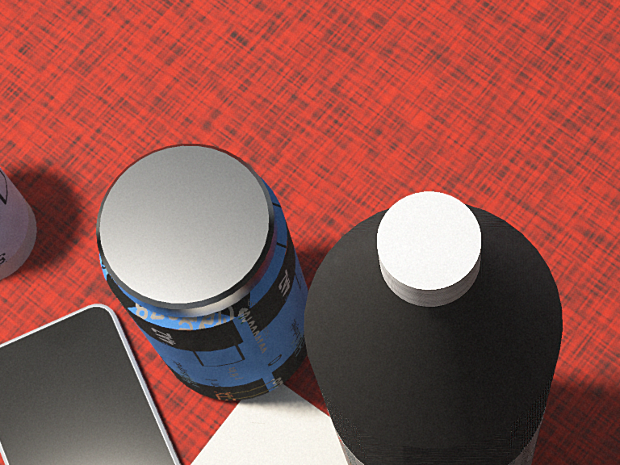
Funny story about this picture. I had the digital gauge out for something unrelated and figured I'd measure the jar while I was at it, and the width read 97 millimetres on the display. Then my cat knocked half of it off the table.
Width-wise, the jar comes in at 97 millimetres.
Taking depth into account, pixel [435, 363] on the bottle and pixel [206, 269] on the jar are 216 millimetres apart.
